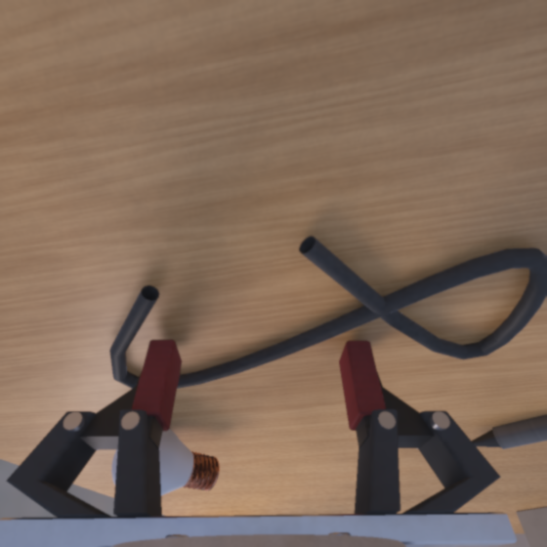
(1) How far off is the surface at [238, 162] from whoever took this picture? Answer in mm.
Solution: 67 mm
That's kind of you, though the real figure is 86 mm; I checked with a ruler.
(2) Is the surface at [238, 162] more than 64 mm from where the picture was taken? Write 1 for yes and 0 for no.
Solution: 1
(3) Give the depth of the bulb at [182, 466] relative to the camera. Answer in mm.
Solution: 211 mm
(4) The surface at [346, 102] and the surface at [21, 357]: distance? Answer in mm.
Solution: 177 mm
